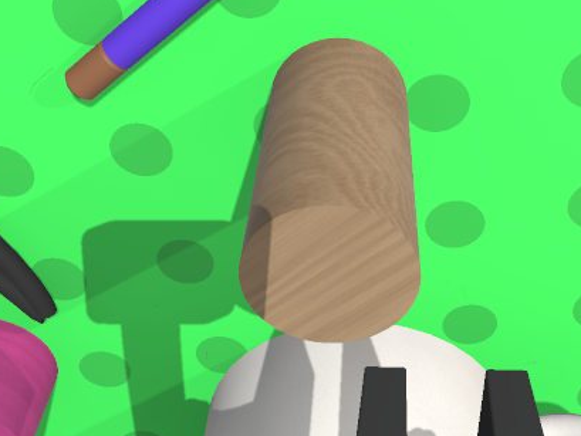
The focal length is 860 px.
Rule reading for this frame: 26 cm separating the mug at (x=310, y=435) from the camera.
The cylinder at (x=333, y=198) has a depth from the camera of 17.3 cm.
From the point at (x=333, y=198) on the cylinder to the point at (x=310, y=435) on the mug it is 11.2 cm.
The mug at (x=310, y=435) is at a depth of 26 cm.
